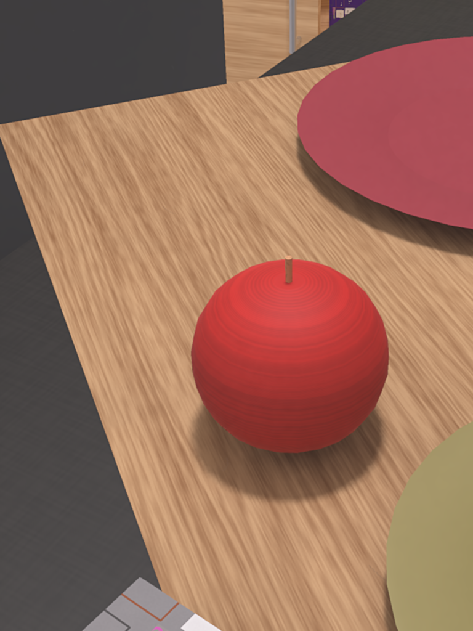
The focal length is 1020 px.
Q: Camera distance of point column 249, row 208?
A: 552 mm
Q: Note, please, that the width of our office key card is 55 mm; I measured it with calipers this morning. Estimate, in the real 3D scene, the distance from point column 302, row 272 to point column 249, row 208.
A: 179 mm
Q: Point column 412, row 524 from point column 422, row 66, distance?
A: 397 mm
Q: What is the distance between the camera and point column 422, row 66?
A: 666 mm
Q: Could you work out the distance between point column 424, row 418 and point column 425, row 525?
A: 71 mm
